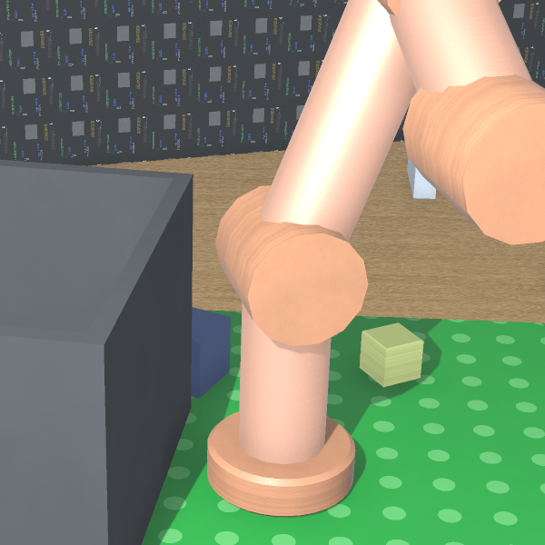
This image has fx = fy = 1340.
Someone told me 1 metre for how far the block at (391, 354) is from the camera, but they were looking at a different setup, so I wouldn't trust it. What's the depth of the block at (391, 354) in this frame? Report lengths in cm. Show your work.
Physical span ≈ 6.0 cm
Edges: (359, 362), (422, 347)
Span in the image = sqrt((422 - 359)^2 + (362 - 347)^2) = 65 px
Depth = focal length * physical span / span in the image = 1340 * 6.0 / 65 = 123.7 cm
